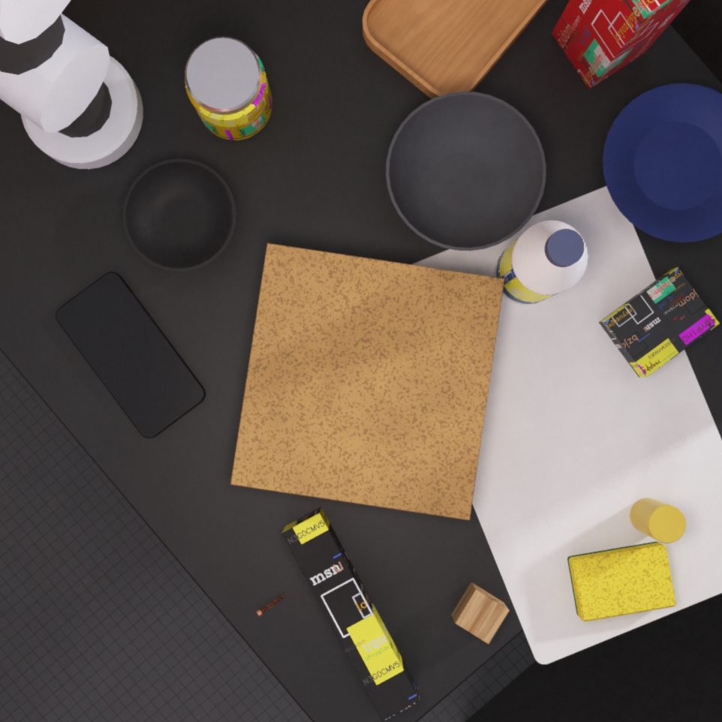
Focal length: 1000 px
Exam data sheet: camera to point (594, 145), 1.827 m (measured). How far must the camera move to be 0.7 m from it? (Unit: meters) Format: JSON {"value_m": 1.127}
